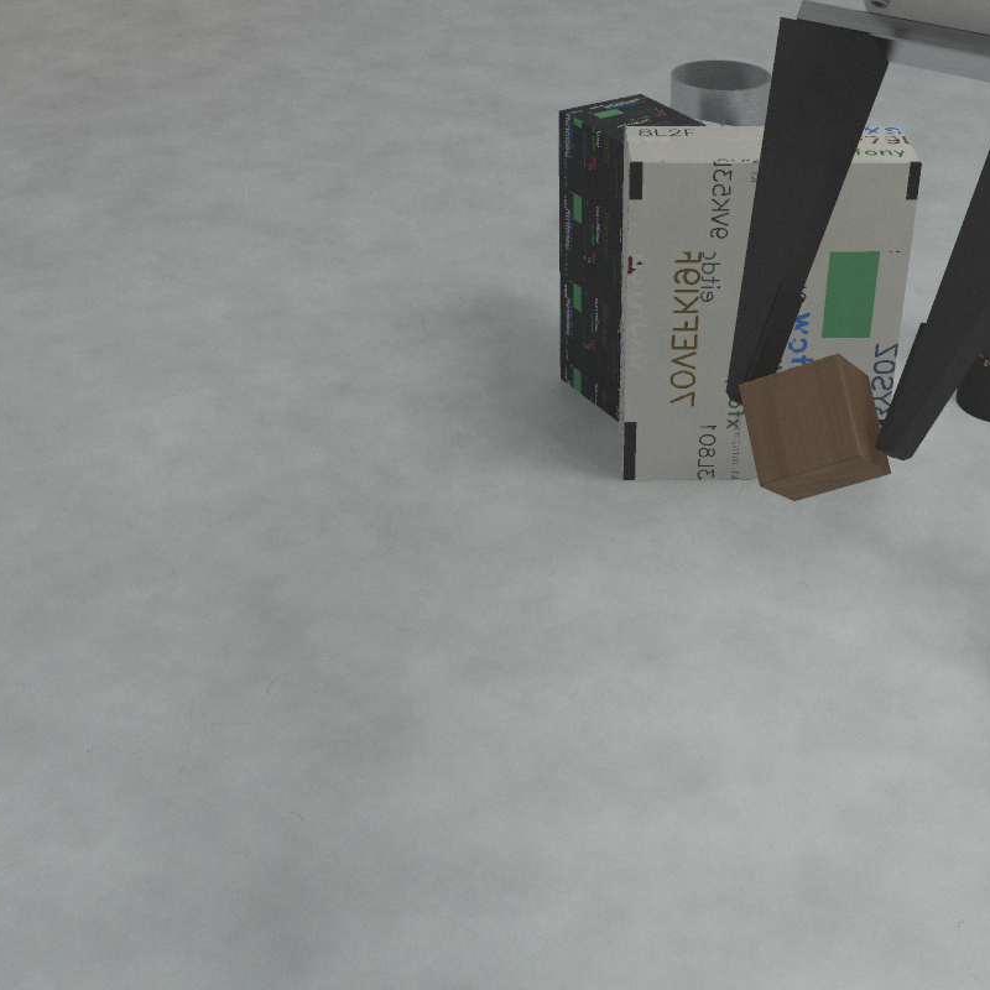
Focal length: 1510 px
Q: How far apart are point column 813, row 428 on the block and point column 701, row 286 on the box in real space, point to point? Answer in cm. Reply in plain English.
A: Measured point to point, point column 813, row 428 on the block and point column 701, row 286 on the box are 51 centimetres apart.
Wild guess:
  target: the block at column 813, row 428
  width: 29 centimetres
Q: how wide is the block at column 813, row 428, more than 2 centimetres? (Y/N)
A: Y
